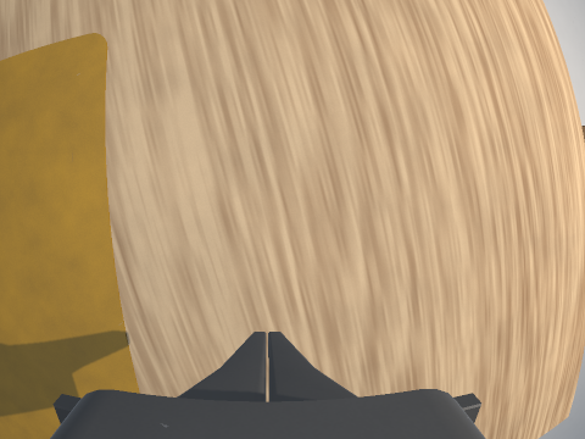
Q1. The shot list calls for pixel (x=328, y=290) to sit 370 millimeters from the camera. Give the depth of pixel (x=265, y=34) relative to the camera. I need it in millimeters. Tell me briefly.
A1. Estimated at 175 millimeters.

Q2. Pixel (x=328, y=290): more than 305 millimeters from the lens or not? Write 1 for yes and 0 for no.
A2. 0

